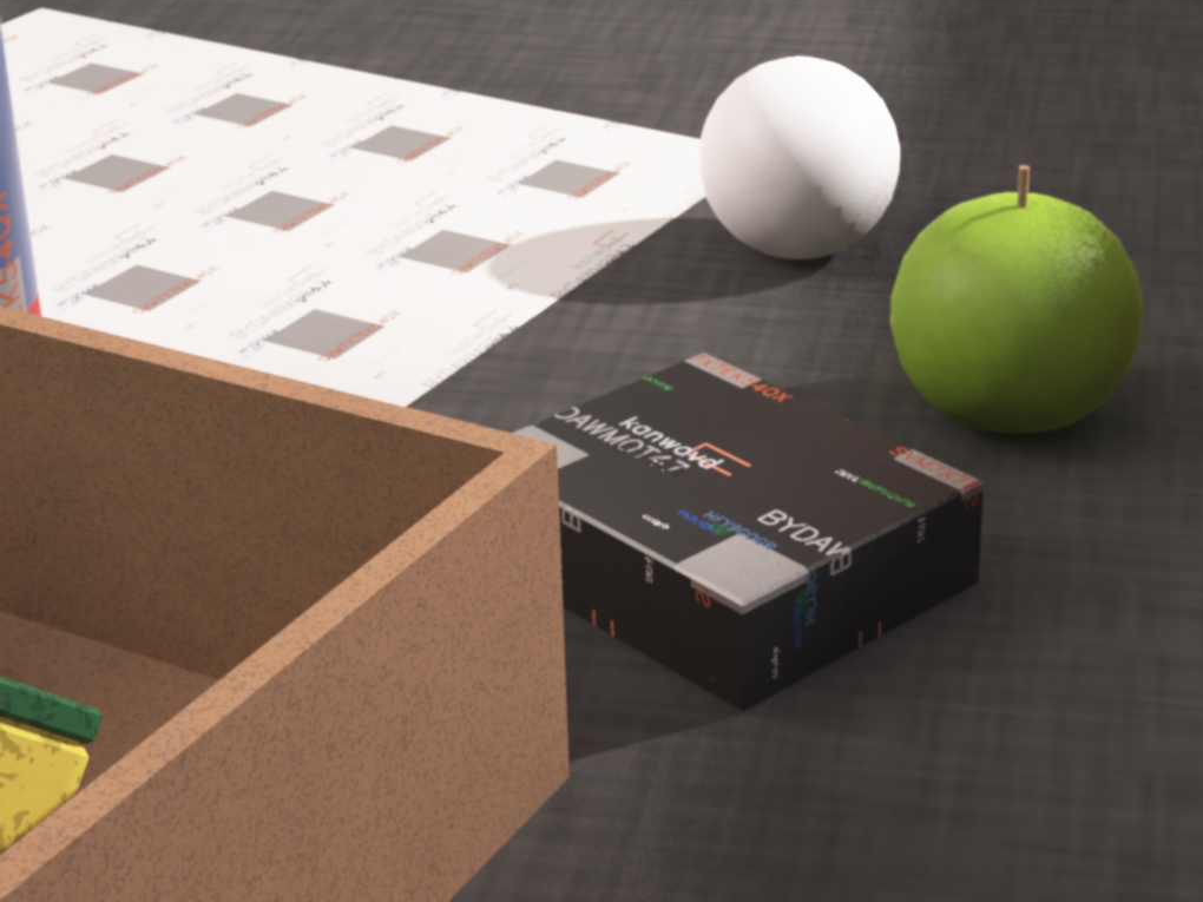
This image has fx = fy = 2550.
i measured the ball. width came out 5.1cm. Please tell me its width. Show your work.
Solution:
Actual span: about 5.1 cm (from the question)
Answer: 5.1 cm
